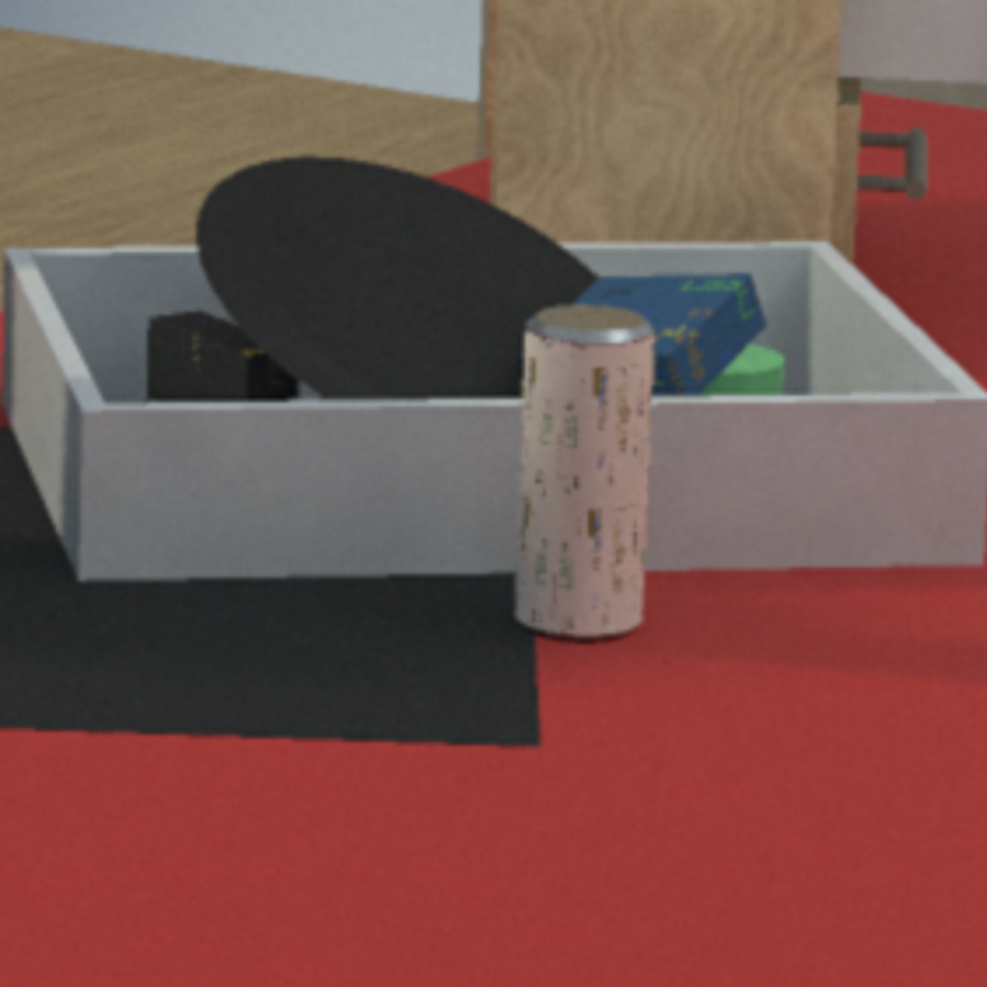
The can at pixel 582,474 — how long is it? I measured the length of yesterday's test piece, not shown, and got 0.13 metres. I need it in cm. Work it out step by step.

Distance: about 251.0 cm
Edges: (576, 642), (591, 307)
Size in pixels = sqrt((591 - 576)^2 + (642 - 307)^2) = 335 px
Focal length: about 6040 px
Real size = distance * size in pixels / focal length = 251.0 * 335 / 6040 = 13.9 cm
